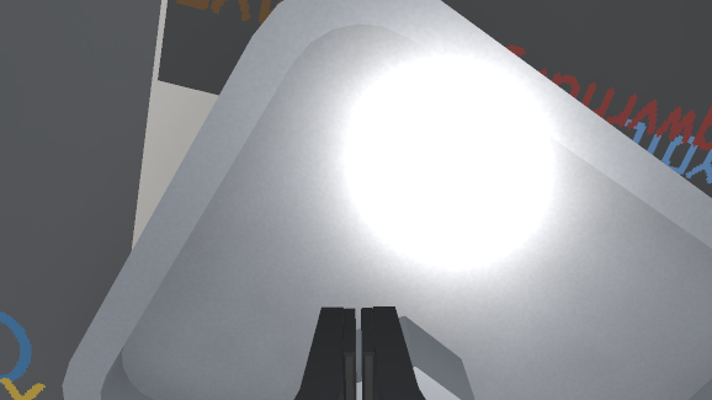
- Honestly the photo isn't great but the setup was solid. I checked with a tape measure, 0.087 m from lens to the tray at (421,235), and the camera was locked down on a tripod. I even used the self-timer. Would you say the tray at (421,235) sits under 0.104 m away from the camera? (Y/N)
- Y
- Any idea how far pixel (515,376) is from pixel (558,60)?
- 0.056 m
